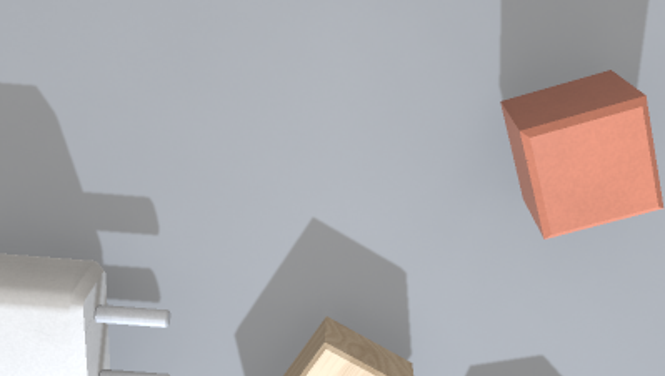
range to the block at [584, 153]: 15.1 centimeters.
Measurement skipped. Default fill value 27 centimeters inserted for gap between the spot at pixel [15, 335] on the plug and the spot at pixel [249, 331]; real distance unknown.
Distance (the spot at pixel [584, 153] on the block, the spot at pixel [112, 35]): 10.5 centimeters.
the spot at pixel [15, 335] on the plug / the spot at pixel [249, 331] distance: 5.6 centimeters.
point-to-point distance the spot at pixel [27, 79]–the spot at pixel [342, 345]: 9.8 centimeters.
